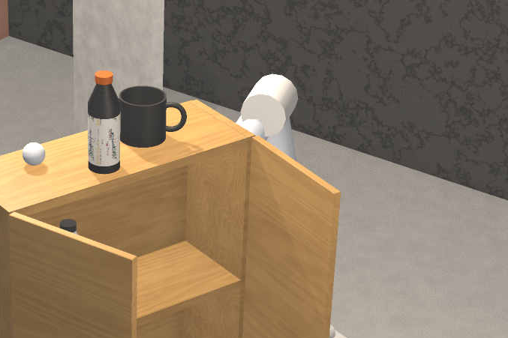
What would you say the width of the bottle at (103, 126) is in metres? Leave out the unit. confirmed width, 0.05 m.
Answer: 0.05
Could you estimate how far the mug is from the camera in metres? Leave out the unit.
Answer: 2.67
